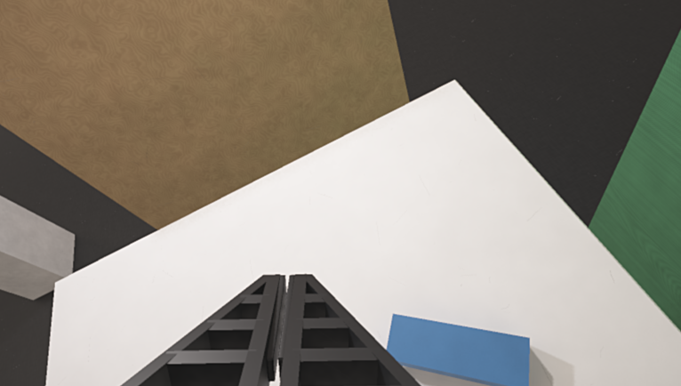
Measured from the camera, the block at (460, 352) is 31 centimetres away.
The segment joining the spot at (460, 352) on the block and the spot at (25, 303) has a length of 209 centimetres.
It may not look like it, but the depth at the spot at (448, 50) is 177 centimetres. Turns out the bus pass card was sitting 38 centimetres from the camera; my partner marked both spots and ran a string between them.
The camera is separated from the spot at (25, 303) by 173 centimetres.
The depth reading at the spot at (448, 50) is 177 centimetres.
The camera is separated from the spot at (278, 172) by 50 centimetres.
